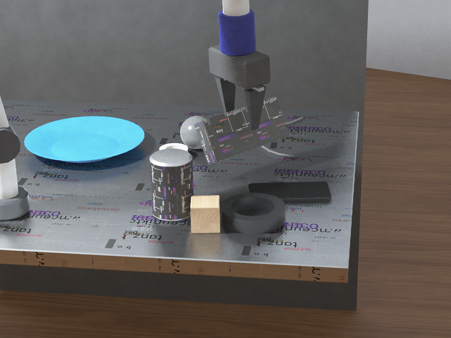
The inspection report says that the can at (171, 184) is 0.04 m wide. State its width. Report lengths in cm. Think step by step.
True span = 4.0 cm (given)
No estimate is needed, so the answer is 4.0 cm.
